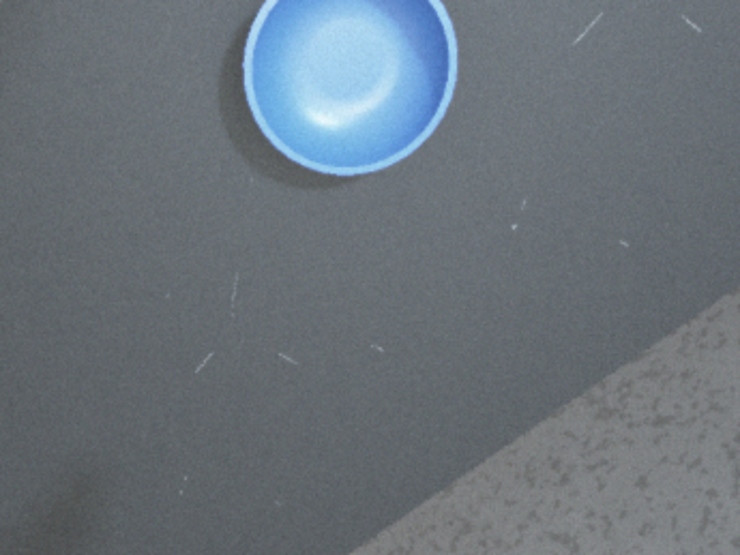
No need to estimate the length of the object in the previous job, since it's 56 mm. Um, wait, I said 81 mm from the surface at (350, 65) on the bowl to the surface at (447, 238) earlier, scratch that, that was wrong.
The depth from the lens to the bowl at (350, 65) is 358 mm.
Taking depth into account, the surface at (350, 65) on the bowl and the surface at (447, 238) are 95 mm apart.
